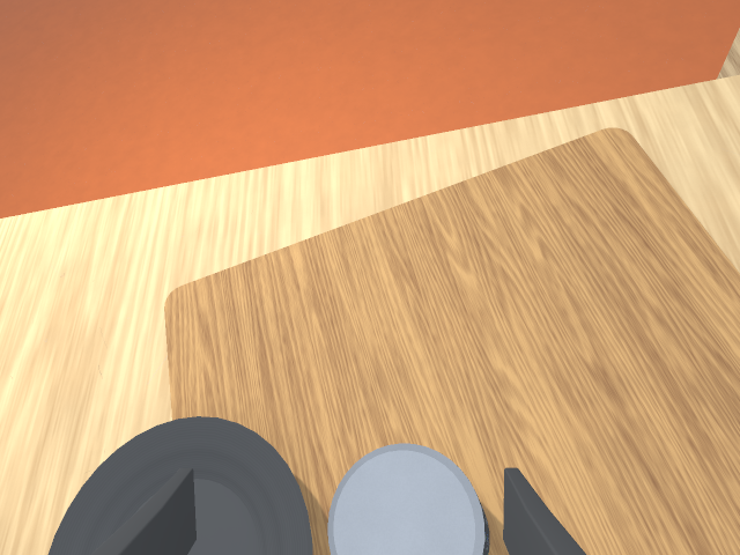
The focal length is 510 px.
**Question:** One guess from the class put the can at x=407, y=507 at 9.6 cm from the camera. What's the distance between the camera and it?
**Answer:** Approx. 23.9 cm.

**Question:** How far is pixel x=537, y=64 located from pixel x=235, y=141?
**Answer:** Approx. 107.6 cm.

